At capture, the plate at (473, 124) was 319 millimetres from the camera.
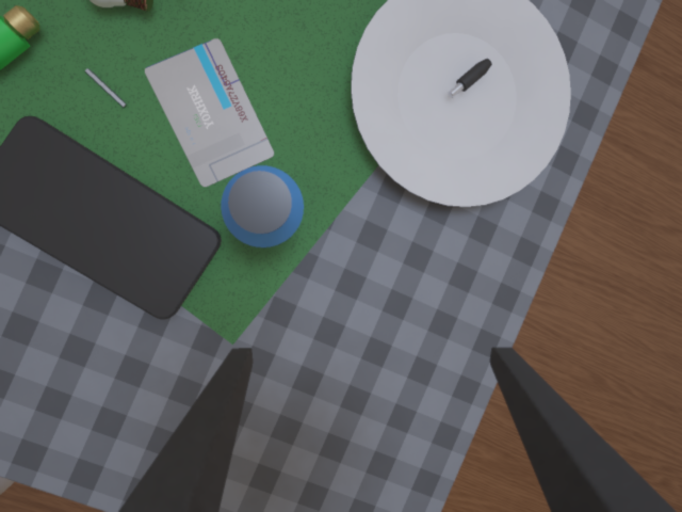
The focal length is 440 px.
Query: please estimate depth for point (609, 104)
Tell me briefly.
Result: It's 339 millimetres away.
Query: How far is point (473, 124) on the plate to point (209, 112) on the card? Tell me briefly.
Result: Straight line: 186 millimetres.
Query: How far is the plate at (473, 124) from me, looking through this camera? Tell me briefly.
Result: The camera is 319 millimetres from the plate at (473, 124).
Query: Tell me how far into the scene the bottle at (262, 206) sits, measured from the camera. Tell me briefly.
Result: 212 millimetres from the camera.
